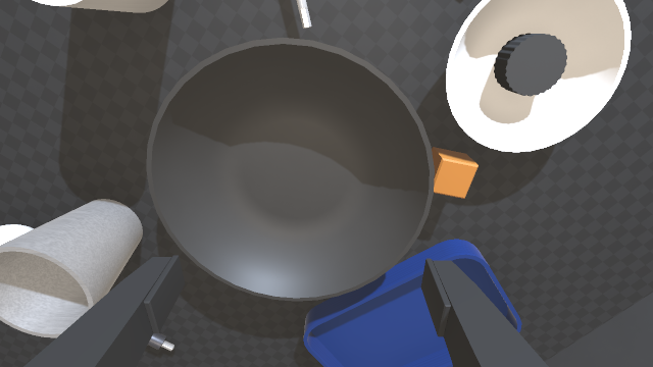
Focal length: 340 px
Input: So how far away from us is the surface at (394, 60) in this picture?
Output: 21 cm.
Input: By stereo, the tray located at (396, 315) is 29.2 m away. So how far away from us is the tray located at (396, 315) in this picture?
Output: About 29.2 cm, going by the photo. Is 29.2 m a typo?
